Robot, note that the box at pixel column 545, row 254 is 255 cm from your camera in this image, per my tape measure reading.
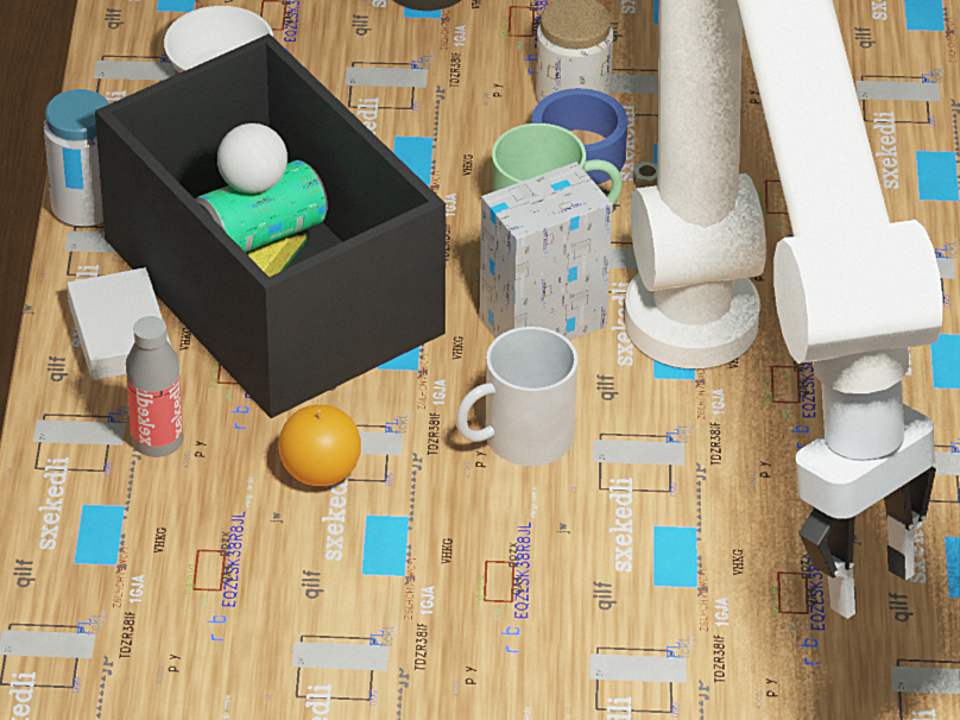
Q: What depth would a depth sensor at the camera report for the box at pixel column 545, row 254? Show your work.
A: Depth ≈ 255.0 cm (from the question)
So the depth is 255.0 cm.
